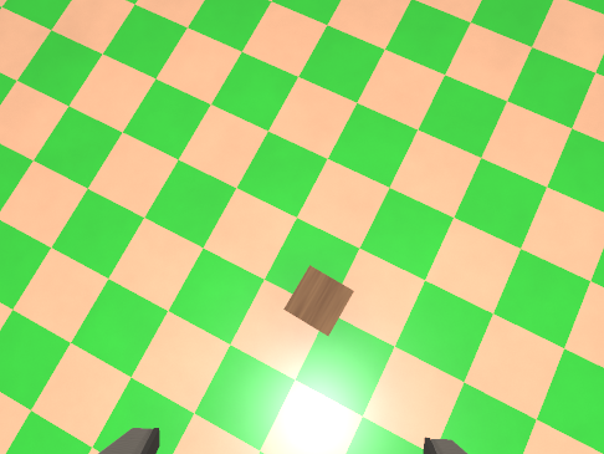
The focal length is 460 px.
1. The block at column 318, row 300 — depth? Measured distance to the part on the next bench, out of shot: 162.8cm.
The block at column 318, row 300 has a depth from the camera of 29.9cm.
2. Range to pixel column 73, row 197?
Relative to the camera, pixel column 73, row 197 sits at a depth of 35.6cm.
